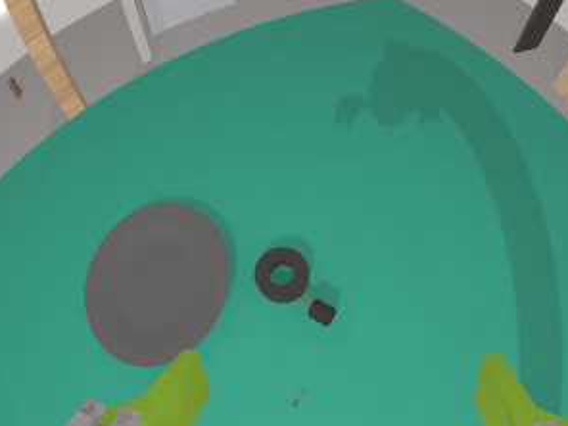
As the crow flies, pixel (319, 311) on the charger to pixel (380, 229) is 15 cm.
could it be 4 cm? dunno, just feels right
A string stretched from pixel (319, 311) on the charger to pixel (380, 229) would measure 15 cm.
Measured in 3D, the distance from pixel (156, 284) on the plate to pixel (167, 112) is 34 cm.
